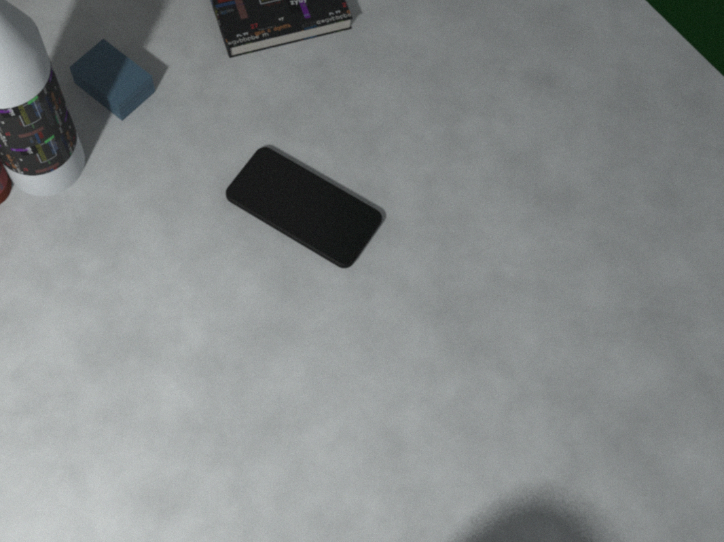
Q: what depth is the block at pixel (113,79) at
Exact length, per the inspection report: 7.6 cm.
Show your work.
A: Physical size ~ 7.6 cm (from the question)
Edges: (83, 55), (142, 102)
Apparent size = sqrt((142 - 83)**2 + (102 - 55)**2) = 75 px
Focal length ~ 940 px
Distance from the camera = focal length * physical size / apparent size = 940 * 7.6 / 75 = 95.3 cm
